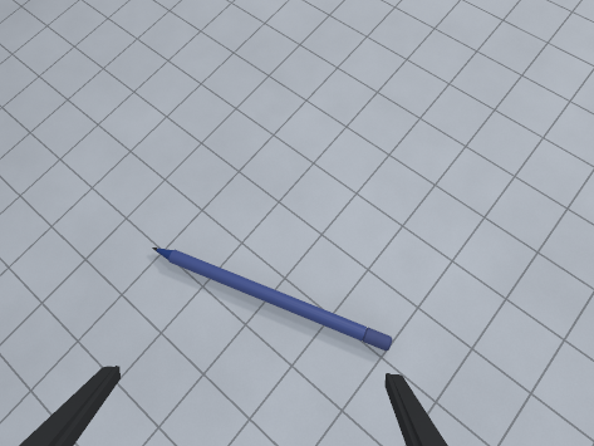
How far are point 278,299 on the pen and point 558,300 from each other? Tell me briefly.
14.7 cm
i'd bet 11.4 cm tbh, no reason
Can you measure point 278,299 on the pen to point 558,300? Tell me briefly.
About 14.7 cm.
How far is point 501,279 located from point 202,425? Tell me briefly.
It's about 17.3 cm.
